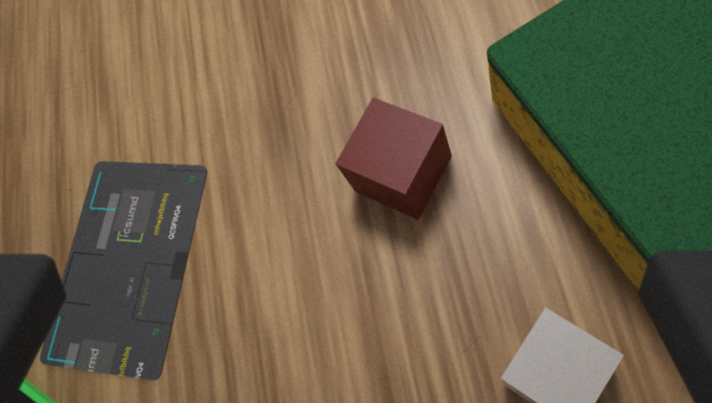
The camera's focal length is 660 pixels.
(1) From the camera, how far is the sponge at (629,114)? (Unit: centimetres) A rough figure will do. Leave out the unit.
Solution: 20
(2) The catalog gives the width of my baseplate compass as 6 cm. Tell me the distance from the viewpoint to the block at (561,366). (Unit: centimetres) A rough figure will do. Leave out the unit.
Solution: 19
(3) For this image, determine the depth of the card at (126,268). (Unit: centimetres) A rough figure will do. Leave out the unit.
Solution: 26
